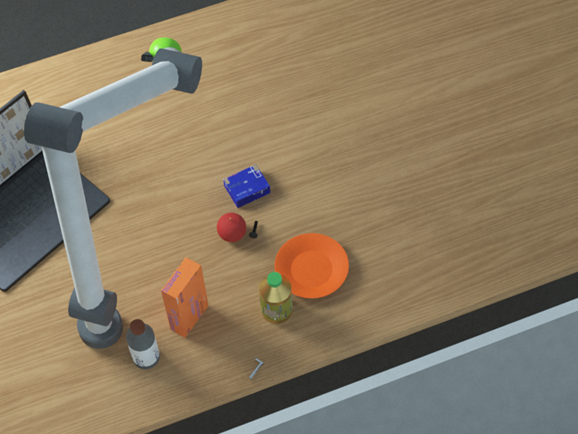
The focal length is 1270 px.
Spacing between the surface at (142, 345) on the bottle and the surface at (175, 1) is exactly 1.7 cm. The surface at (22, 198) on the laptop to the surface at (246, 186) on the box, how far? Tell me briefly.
Around 0.51 m, point to point.
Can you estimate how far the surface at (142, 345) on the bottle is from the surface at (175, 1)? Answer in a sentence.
It looks closer to 1.7 m, so I'd double-check that 1.7 cm.
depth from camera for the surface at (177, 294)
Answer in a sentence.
I'd estimate 2.55 m.
